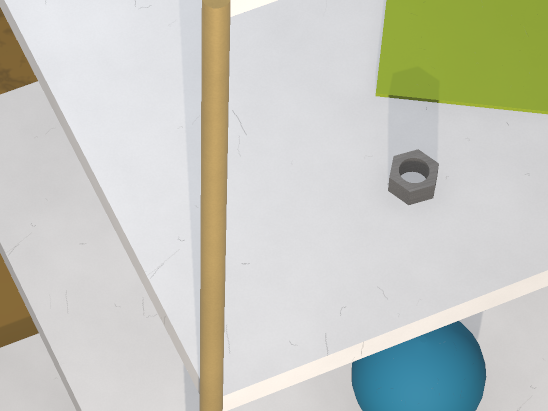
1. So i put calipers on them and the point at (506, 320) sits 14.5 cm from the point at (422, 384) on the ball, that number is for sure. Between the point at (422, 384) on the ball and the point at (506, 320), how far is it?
14.5 cm.
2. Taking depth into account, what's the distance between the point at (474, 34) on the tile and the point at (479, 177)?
About 10.1 cm.
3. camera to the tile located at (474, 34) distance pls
About 160.6 cm.
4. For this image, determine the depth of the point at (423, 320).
About 150 cm.
